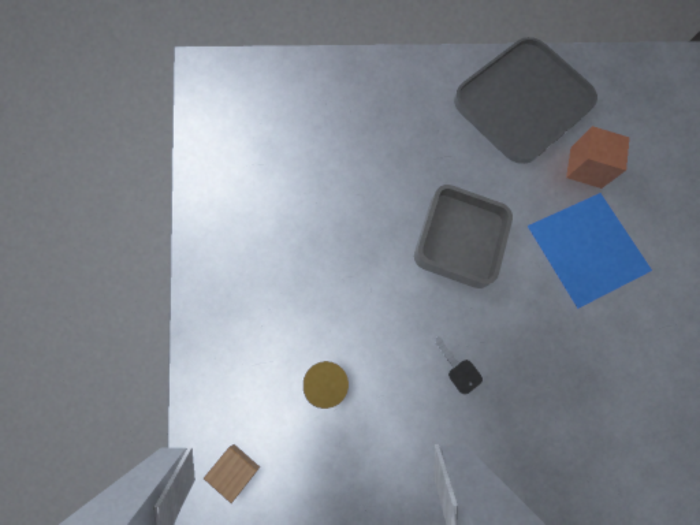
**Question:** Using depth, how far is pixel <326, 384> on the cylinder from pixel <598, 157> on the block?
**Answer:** about 382 mm

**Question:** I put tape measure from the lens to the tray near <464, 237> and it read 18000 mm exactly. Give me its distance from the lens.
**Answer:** I think there's been a mix-up: it looks like 505 mm, not 18000 mm.

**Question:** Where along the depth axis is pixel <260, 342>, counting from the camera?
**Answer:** about 454 mm

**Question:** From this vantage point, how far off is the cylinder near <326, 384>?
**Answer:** about 400 mm

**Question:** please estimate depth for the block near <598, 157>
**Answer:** about 504 mm

